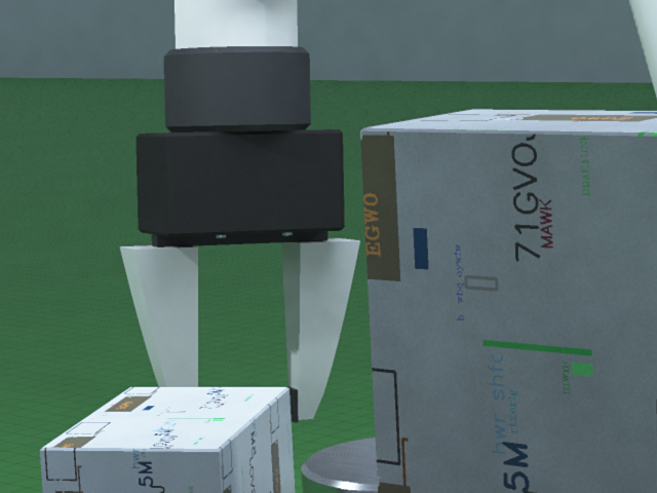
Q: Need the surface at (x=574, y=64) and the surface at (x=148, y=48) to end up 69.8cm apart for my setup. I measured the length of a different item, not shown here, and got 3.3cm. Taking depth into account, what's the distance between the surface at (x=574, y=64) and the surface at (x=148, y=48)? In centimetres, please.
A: 133.6cm.
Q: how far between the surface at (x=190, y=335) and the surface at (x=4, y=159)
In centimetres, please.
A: 238.5cm.
